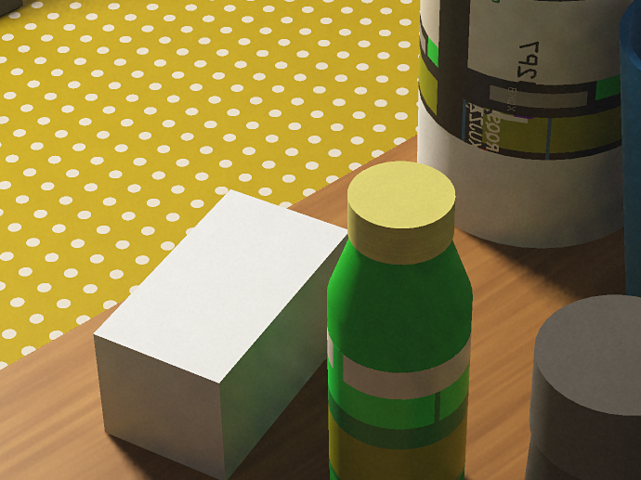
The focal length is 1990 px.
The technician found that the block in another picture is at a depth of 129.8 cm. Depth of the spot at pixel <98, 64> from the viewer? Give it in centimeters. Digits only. 195.7
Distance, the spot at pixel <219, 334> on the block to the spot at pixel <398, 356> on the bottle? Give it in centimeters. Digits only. 7.9
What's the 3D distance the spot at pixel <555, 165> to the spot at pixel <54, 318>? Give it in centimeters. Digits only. 102.7
